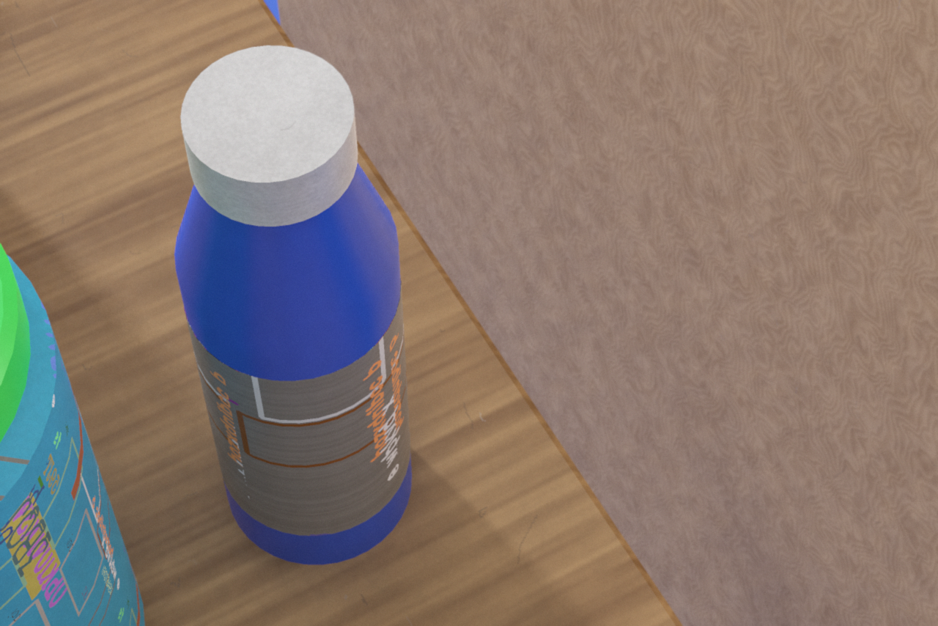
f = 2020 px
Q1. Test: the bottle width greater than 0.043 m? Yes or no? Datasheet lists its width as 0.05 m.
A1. Yes.

